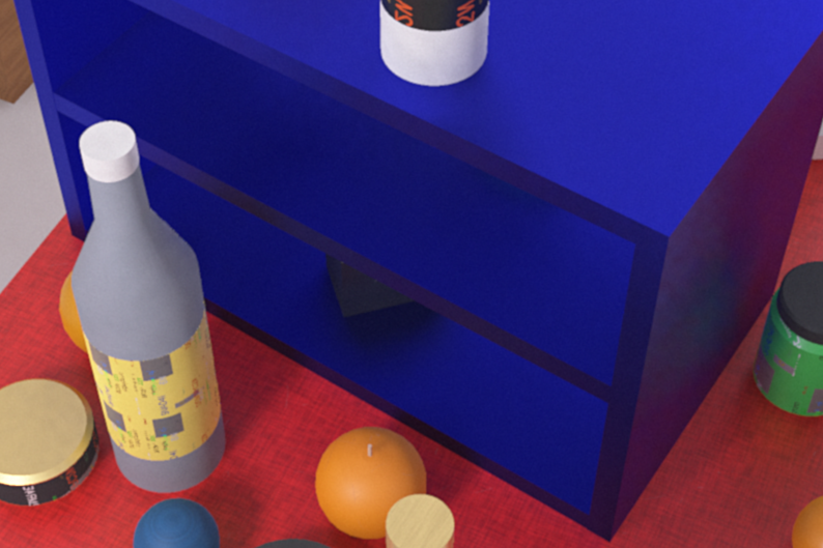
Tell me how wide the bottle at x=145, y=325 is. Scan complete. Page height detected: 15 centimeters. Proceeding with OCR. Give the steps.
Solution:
Depth ~ 91.6 cm
Edge pixels: (81, 321), (201, 291)
Size in the image = sqrt((201 - 81)**2 + (321 - 291)**2) = 124 px
Focal length ~ 1540 px
Physical size = depth * size in the image / focal length = 91.6 * 124 / 1540 = 7.4 cm
